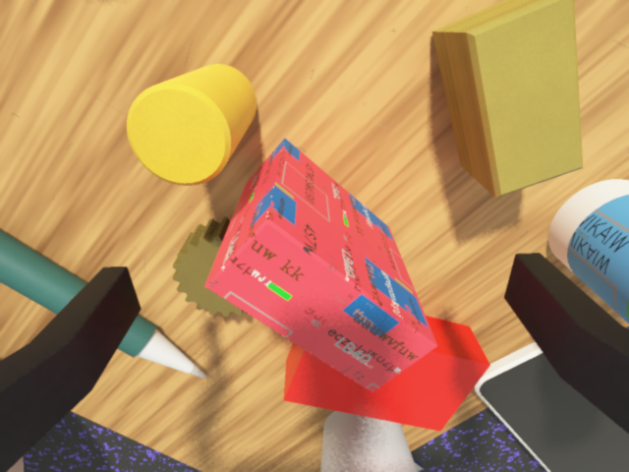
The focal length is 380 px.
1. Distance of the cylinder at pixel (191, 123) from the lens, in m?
approx. 0.095 m
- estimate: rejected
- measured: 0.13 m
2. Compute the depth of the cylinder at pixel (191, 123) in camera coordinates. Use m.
0.13 m
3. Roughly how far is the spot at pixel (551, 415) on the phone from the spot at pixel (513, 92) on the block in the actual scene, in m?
approx. 0.289 m
